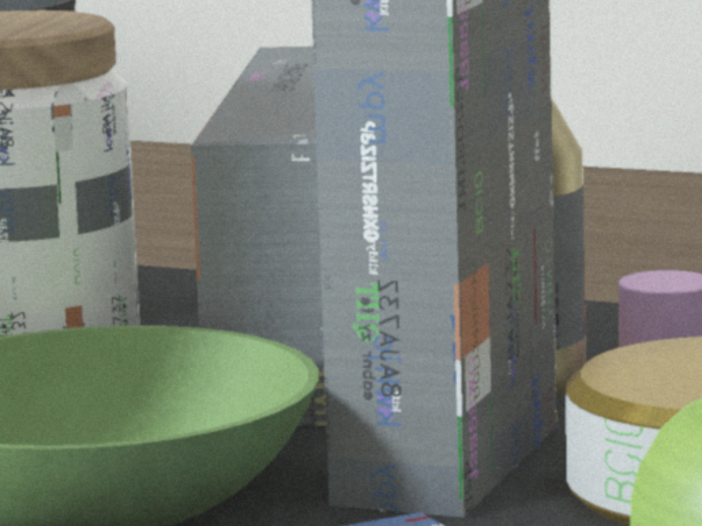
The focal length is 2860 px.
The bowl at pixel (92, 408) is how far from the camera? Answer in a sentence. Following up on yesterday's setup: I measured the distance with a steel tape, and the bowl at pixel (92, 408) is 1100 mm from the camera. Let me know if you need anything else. The camera is 1100 mm from the bowl at pixel (92, 408).
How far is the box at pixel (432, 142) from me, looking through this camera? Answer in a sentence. It's 988 mm away.
